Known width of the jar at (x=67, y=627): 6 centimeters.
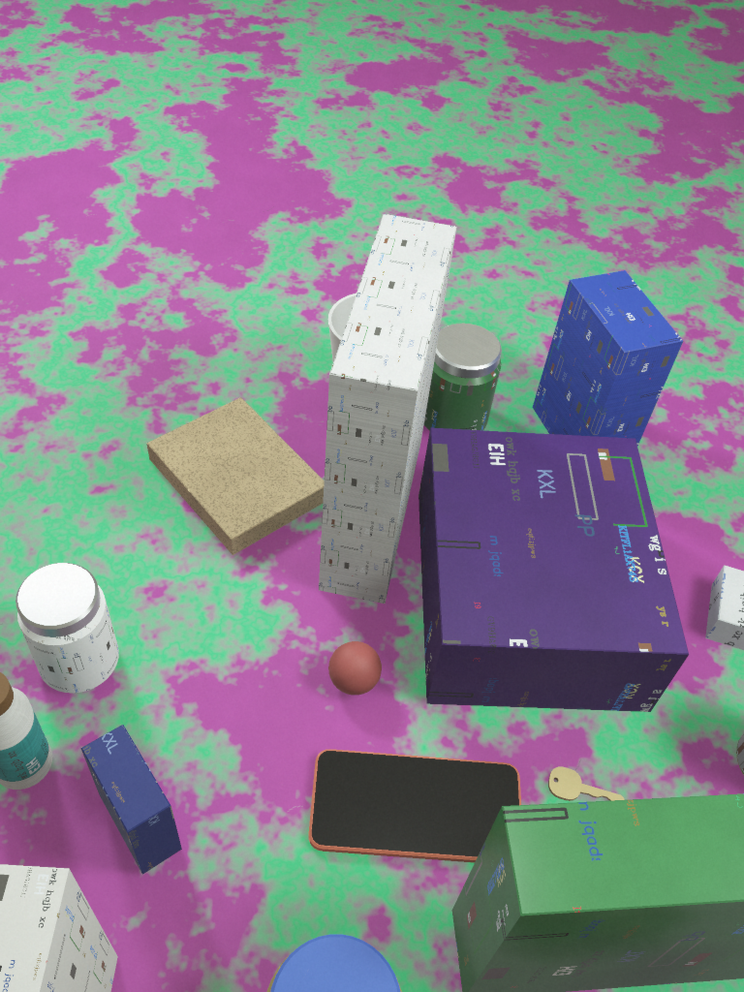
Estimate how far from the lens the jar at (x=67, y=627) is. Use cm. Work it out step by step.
True size = 6.0 cm (your figure)
Opposite edges: (26, 641), (108, 614)
Size in the image = sqrt((108 - 26)**2 + (641 - 614)**2) = 86 px
Focal length ~ 920 px
Distance from the camera = focal length * true size / size in the image = 920 * 6.0 / 86 = 64.2 cm
